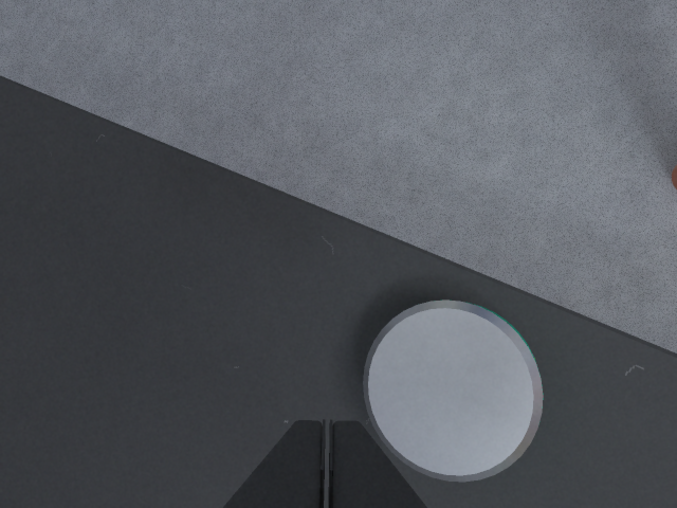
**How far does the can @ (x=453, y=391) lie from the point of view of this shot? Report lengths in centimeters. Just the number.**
22.4

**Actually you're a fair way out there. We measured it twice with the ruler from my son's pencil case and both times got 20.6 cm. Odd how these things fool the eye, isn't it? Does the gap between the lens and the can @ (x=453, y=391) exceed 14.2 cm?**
Yes.

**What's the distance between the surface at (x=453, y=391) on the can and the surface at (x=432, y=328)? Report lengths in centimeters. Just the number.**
2.8

